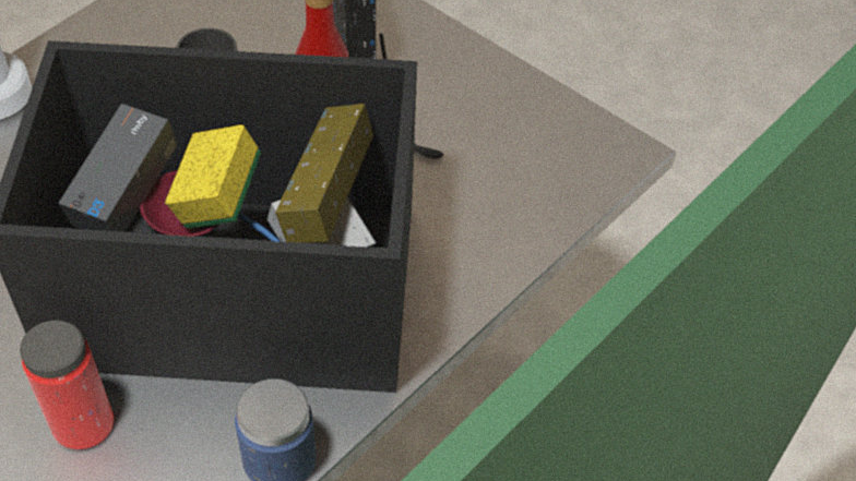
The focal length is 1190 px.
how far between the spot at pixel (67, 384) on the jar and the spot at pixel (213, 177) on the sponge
9.5 inches
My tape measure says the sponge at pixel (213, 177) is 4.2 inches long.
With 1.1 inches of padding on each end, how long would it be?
6.4 inches
